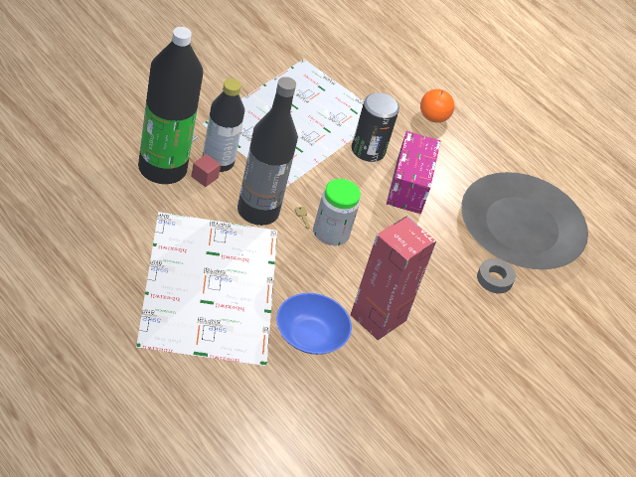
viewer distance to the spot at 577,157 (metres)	2.64
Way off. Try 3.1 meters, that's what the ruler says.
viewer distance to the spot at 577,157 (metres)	3.1
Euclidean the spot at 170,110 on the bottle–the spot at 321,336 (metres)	0.53
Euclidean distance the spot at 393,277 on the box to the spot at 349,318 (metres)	0.15
